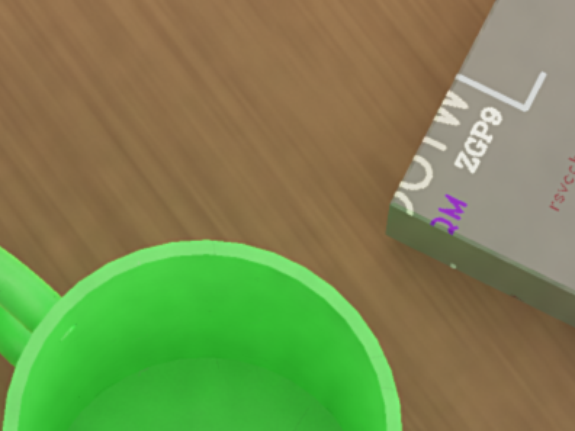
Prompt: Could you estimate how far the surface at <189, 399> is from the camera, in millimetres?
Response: 881 millimeters

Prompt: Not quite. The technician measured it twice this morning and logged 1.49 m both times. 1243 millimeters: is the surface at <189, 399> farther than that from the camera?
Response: Yes

